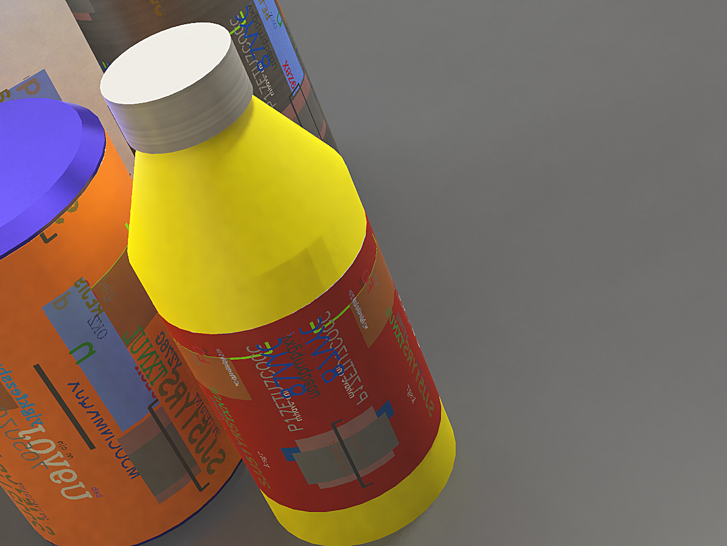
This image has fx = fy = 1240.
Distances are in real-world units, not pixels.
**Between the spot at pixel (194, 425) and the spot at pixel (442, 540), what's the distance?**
2.9 in

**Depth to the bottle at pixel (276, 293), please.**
10.7 in

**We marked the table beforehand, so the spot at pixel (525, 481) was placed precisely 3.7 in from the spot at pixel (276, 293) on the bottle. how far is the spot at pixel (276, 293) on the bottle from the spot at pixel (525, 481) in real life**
3.7 in

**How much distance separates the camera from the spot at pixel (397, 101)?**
18.8 in

